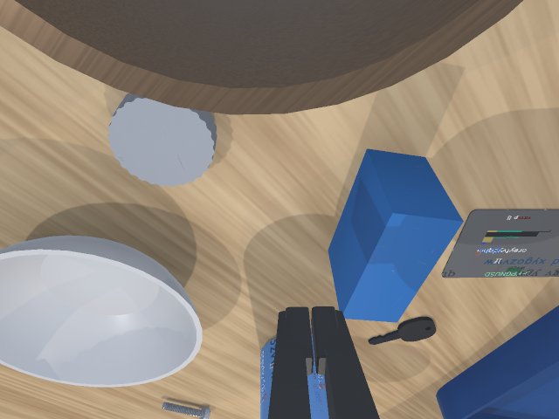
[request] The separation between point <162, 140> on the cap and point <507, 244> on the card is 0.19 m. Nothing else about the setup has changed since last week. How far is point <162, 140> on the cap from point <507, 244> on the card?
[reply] 0.19 m
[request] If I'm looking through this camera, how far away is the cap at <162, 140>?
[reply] 0.153 m
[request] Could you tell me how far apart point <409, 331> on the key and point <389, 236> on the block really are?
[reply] 0.147 m
